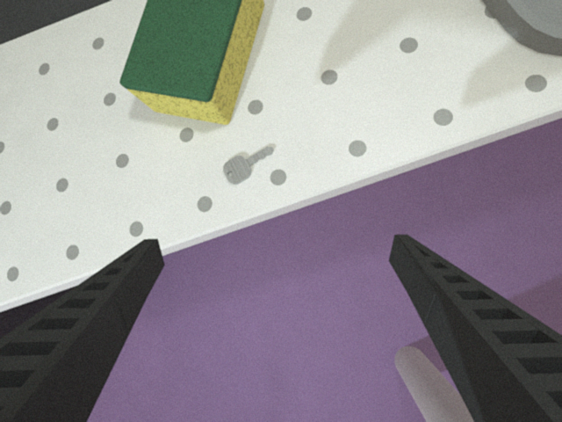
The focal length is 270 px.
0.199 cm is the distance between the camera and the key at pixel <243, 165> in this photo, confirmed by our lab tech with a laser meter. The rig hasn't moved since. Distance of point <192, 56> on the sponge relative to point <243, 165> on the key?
about 0.077 m
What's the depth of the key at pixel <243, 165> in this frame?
0.199 cm can't be right. It looks like about 0.199 m.
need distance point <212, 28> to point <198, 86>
about 0.041 m
